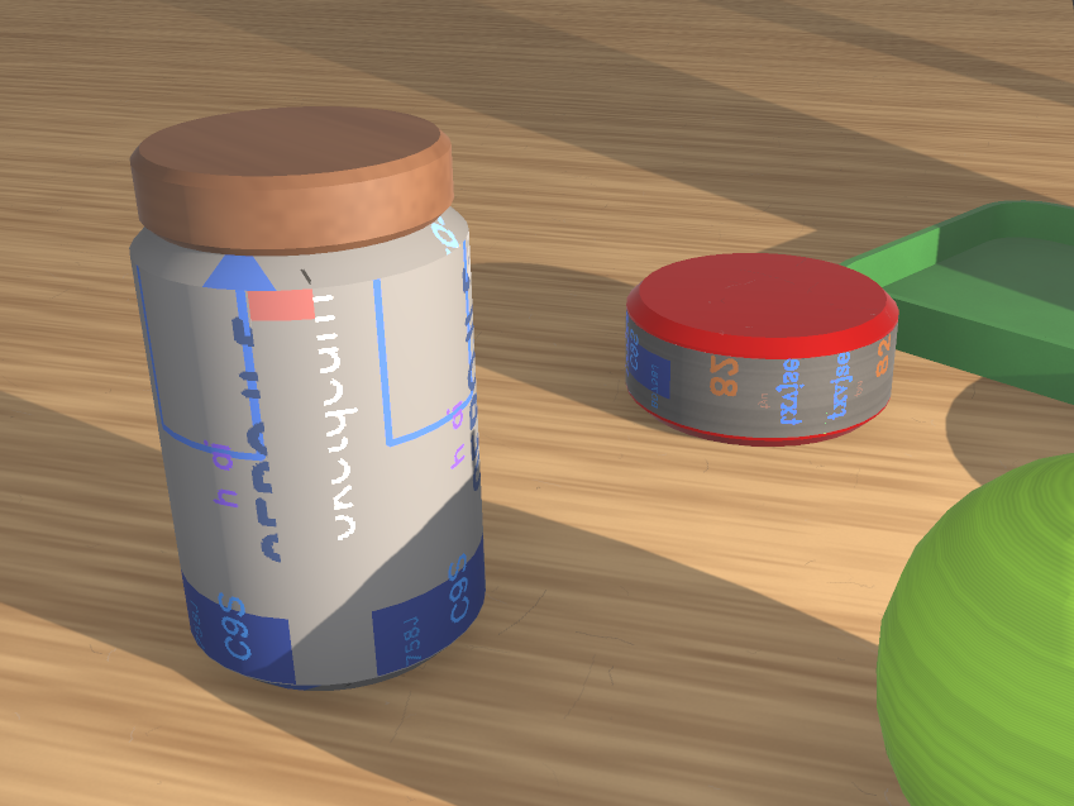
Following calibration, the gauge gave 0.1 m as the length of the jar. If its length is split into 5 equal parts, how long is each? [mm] That comes to 20mm.
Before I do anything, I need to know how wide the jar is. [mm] 53mm
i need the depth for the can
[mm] 302mm.
